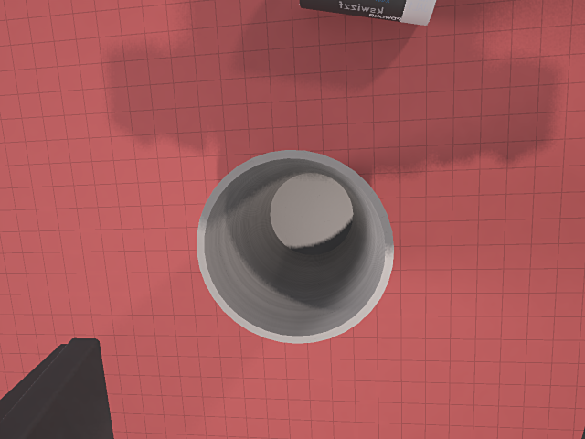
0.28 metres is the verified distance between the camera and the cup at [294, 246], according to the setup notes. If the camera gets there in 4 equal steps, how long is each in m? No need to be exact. It works out to 0.07 metres.
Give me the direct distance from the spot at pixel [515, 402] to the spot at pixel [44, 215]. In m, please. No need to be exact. The direct distance between the spot at pixel [515, 402] and the spot at pixel [44, 215] works out to 0.34 metres.
